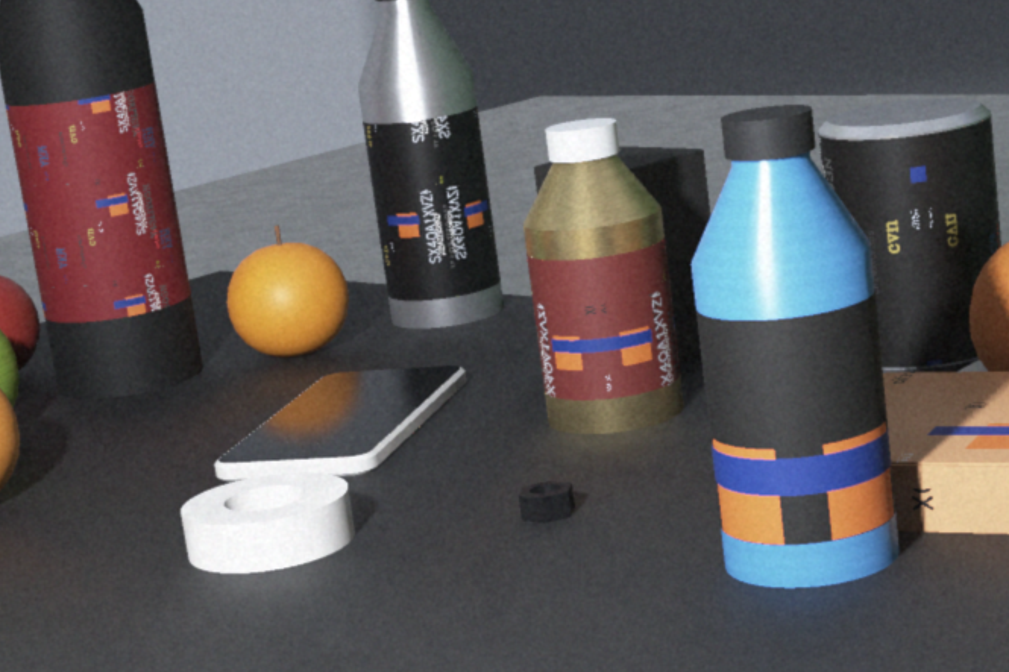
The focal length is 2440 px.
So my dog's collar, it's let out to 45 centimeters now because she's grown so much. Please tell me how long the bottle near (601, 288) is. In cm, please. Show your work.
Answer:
Distance from the camera ≈ 102.8 cm
Edges: (579, 120), (618, 432)
Size in the image = √((618 - 579)² + (432 - 120)²) = 314 px
True size = distance from the camera × size in the image / focal length = 102.8 × 314 / 2440 = 13.2 cm
